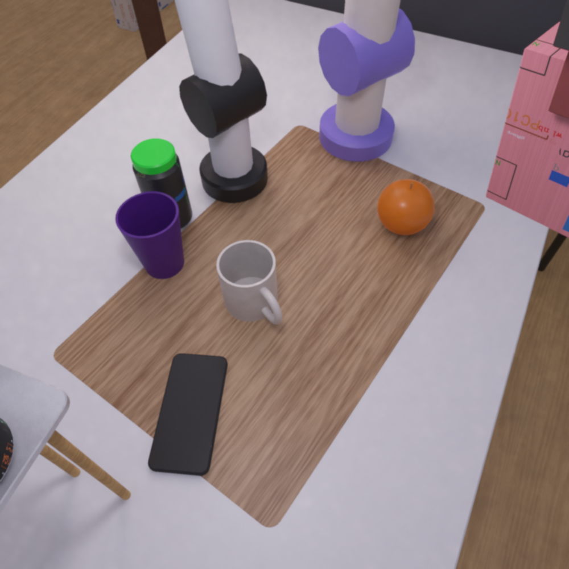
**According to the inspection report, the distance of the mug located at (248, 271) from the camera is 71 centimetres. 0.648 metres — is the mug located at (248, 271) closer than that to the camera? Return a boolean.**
false

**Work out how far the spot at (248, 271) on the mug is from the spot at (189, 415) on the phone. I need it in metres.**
about 0.218 metres

